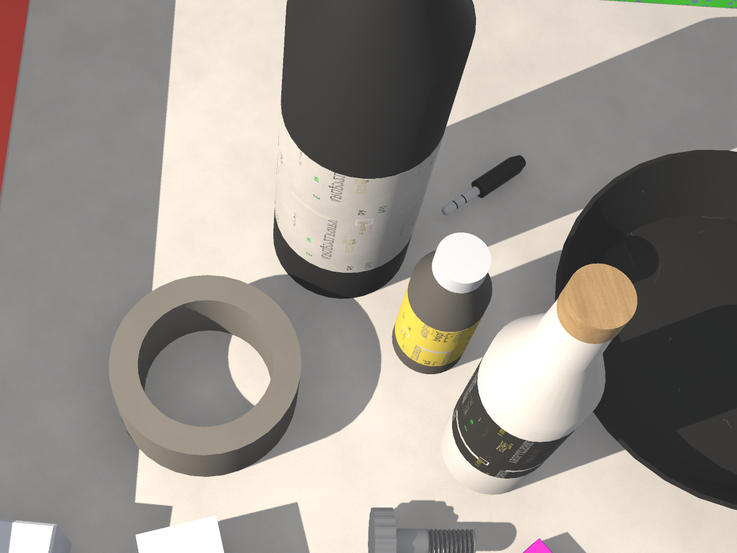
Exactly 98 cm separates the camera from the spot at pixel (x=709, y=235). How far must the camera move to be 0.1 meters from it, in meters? 0.88 meters
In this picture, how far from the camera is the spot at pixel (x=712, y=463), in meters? about 0.891 meters
